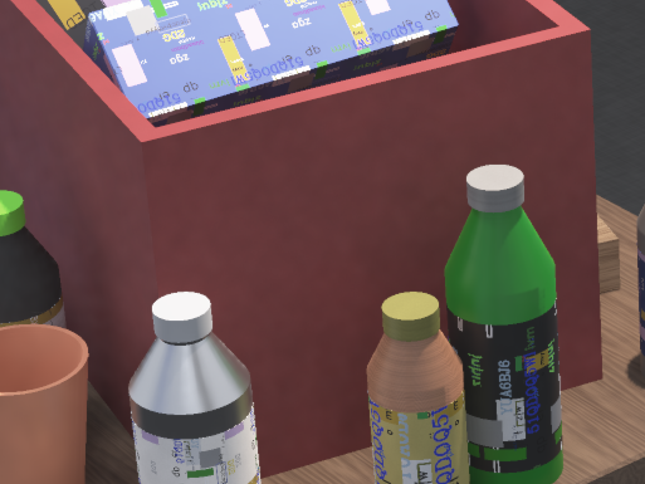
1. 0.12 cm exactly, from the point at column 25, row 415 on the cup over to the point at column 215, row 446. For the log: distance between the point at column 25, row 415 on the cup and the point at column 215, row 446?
Roughly 0.12 m. The 0.12 cm figure must have the wrong number or unit.
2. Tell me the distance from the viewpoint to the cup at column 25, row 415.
about 1.73 m
